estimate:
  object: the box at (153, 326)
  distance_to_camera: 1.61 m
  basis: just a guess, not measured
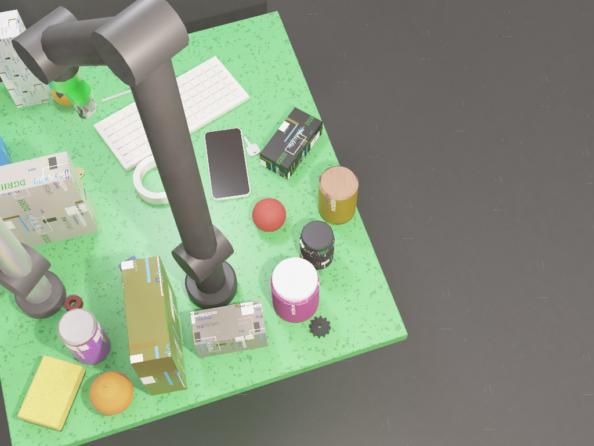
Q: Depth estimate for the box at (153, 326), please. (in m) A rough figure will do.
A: 1.33
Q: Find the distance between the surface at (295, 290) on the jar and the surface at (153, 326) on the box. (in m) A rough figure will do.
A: 0.26
